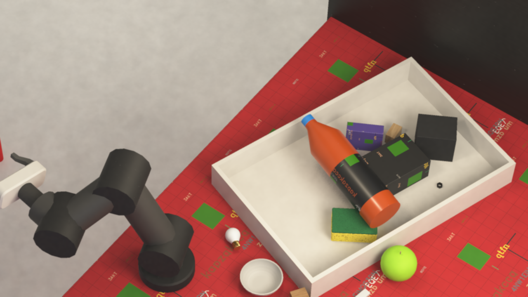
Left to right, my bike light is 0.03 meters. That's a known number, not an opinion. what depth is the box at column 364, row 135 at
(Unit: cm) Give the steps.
Real size ≈ 8.7 cm
Edges: (346, 135), (382, 138)
Size in pixels = √((382 - 346)² + (138 - 135)²) = 36 px
Focal length ≈ 1650 px
Distance = focal length · real size / size in pixels = 1650 · 8.7 / 36 = 398.7 cm
